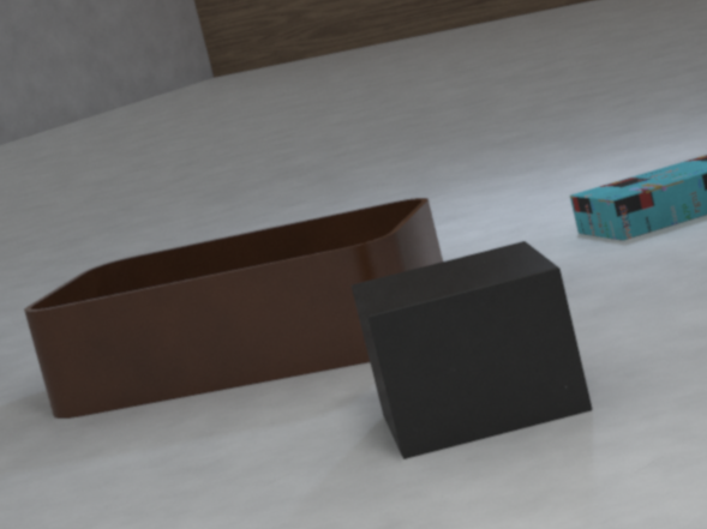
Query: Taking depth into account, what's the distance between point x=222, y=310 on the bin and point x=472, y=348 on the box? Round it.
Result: 0.36 m
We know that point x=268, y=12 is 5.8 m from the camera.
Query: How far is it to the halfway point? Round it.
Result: 2.9 m
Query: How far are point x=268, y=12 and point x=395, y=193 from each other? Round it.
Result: 3.45 m
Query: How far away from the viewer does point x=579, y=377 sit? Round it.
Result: 1.22 m
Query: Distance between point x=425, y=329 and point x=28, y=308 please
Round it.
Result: 0.49 m
